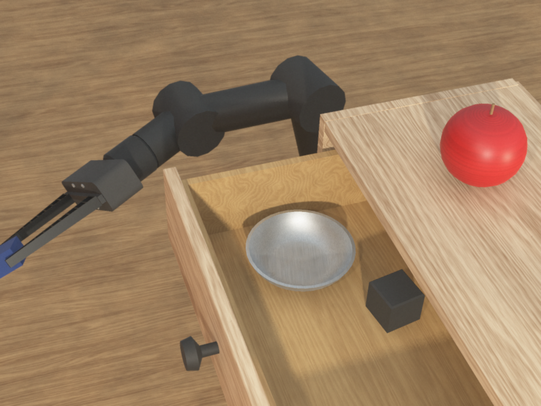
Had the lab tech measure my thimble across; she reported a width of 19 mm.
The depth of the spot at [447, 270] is 663 mm.
